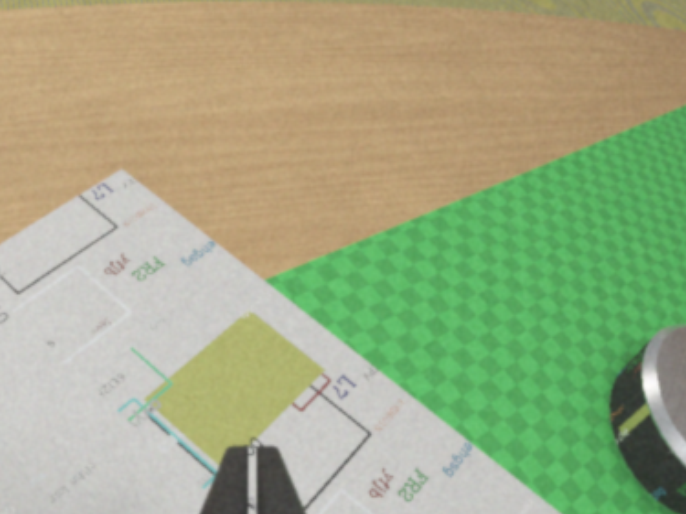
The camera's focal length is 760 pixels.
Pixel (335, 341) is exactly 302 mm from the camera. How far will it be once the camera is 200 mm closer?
Going by the figure you gave, it's 102 mm.
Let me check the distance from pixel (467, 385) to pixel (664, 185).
It comes to 236 mm.
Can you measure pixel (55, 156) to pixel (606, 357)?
I get 270 mm.
